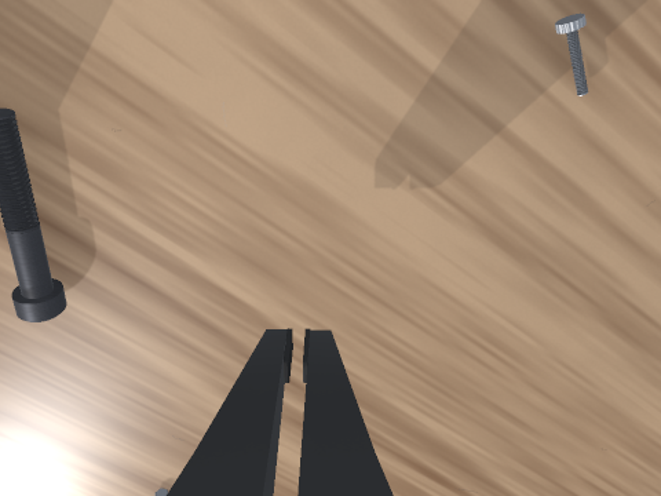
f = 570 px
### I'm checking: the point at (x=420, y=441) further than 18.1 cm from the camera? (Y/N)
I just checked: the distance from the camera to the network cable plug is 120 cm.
Y

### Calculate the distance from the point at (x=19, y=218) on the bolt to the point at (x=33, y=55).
roughly 4.7 cm

